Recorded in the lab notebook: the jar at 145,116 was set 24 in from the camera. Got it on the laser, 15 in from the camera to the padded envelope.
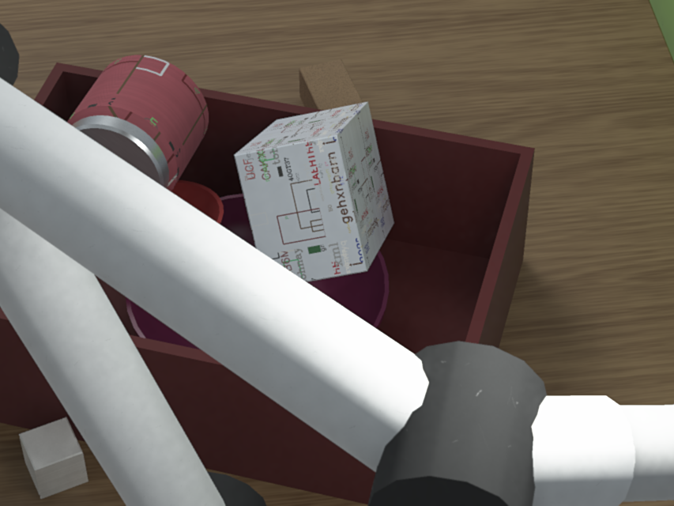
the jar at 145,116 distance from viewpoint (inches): 24
